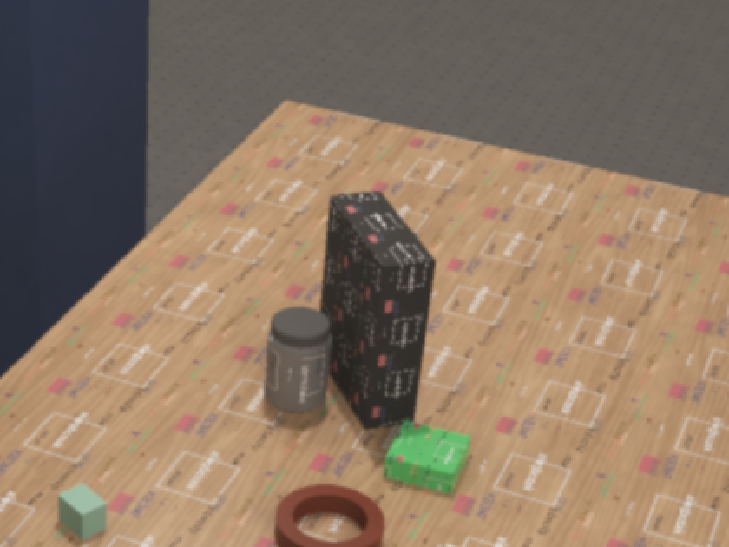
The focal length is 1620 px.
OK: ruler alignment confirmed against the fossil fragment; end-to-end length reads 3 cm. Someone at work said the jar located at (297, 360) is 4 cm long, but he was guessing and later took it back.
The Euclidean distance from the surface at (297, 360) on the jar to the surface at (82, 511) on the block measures 32 cm.
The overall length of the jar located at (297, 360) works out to 12 cm.
